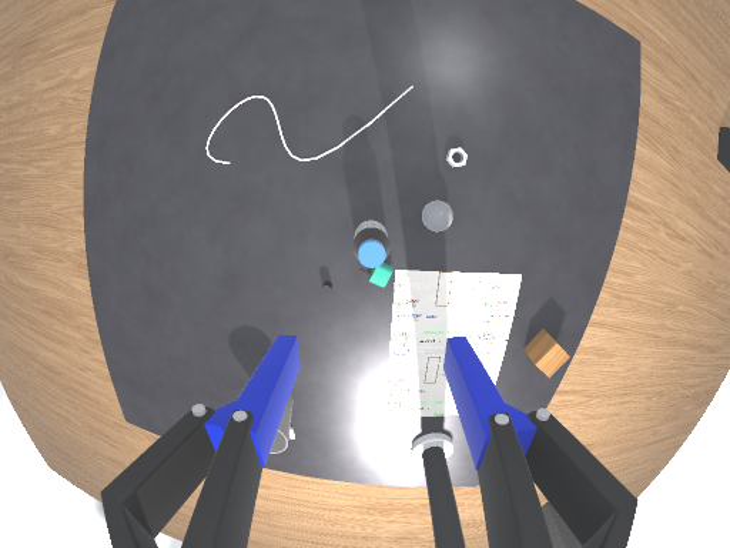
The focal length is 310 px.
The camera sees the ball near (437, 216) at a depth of 0.396 meters.
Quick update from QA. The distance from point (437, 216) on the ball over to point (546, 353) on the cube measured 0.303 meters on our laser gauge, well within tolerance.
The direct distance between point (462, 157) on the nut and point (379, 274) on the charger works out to 0.203 meters.
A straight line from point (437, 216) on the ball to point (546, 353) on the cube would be 0.303 meters long.
